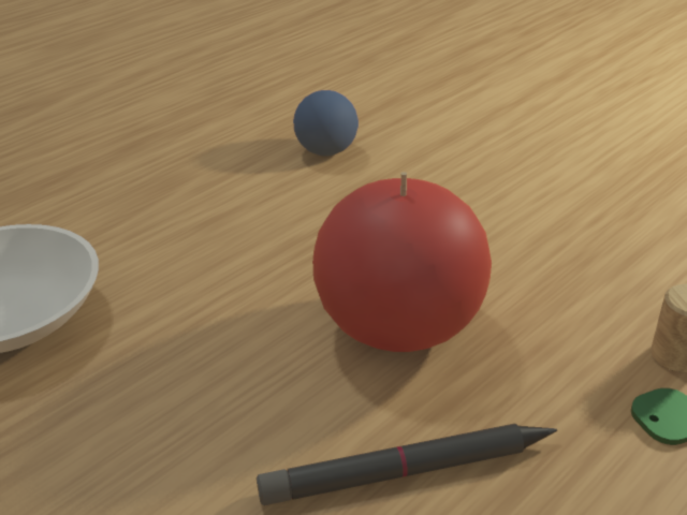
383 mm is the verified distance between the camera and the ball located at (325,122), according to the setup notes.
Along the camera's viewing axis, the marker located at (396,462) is 244 mm out.
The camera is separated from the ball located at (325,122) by 383 mm.
